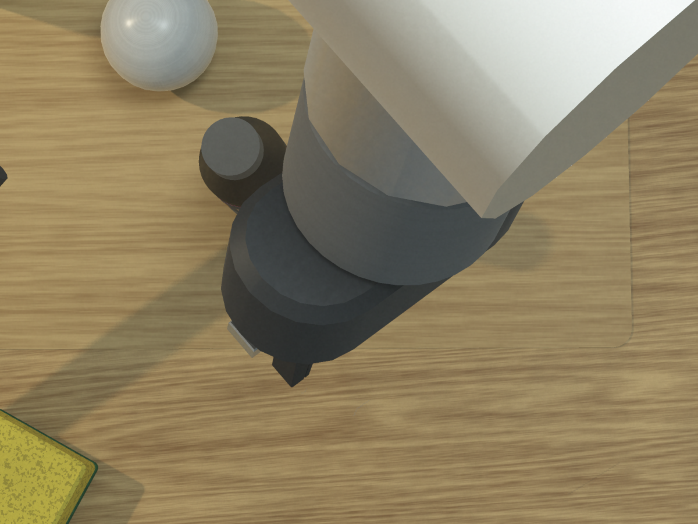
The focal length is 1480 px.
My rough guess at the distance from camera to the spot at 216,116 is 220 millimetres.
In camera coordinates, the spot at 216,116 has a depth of 870 millimetres.
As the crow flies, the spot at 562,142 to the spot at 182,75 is 517 millimetres.
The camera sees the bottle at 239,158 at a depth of 744 millimetres.
